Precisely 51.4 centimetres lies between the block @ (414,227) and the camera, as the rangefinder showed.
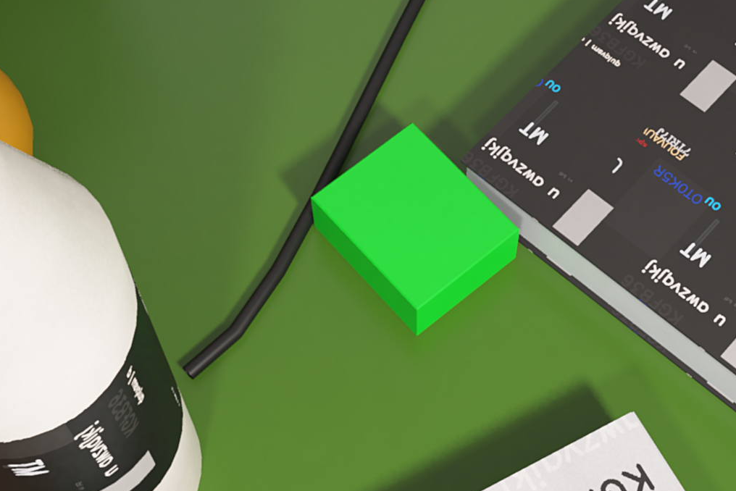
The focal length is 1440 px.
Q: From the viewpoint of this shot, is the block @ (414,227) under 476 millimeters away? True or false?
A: false
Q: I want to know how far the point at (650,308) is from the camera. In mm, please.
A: about 496 millimeters
